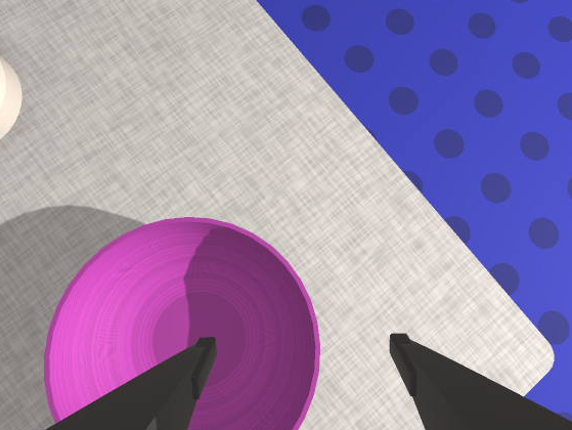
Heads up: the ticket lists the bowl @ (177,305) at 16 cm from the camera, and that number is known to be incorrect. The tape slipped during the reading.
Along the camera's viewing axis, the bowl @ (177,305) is 25.1 cm out.
